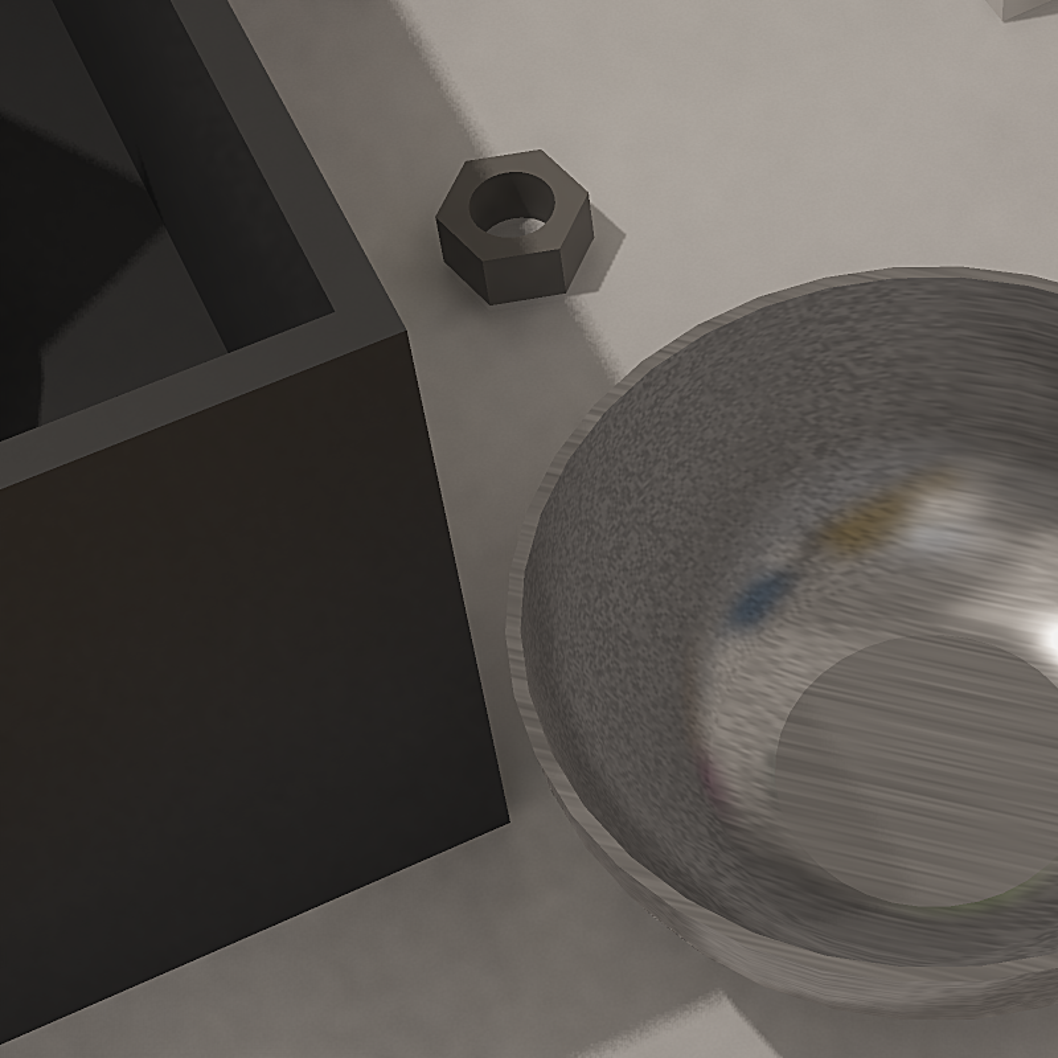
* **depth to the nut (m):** 0.78
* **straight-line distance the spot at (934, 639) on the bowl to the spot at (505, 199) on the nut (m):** 0.16
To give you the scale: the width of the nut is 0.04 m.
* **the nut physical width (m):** 0.04
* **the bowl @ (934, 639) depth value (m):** 0.78
